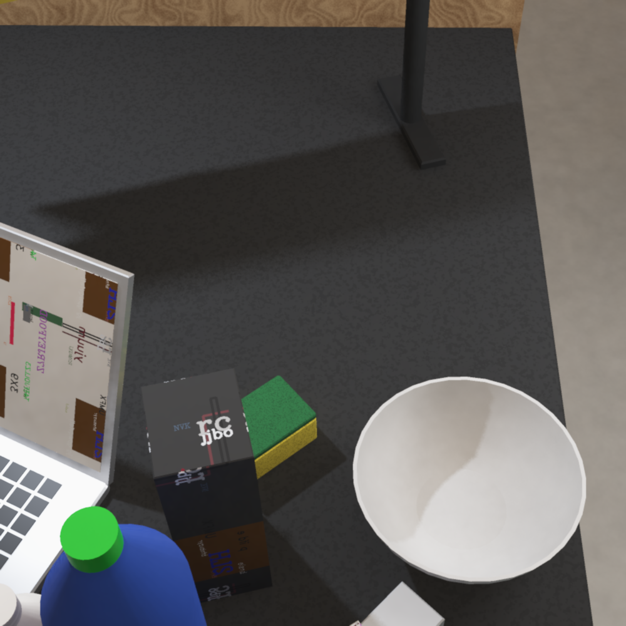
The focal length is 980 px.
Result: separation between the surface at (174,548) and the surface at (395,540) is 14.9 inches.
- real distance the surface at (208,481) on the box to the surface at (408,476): 13.8 inches
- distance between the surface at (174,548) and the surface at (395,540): 14.9 inches
